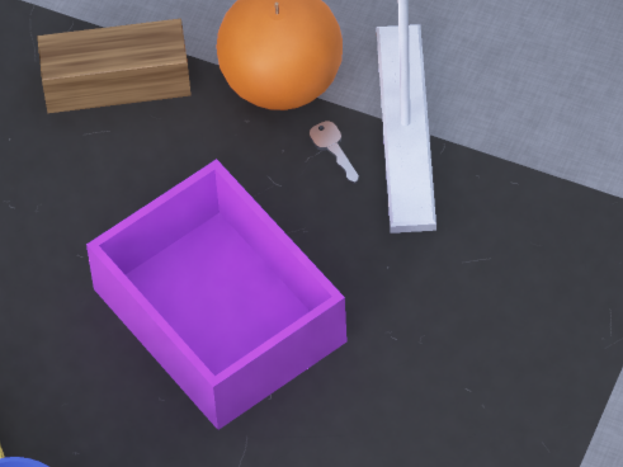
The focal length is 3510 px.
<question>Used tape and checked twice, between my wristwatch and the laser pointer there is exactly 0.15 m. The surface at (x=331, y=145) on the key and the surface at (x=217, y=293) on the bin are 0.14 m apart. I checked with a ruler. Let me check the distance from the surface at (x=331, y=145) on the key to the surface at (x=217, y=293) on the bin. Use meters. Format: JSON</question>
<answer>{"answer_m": 0.14}</answer>
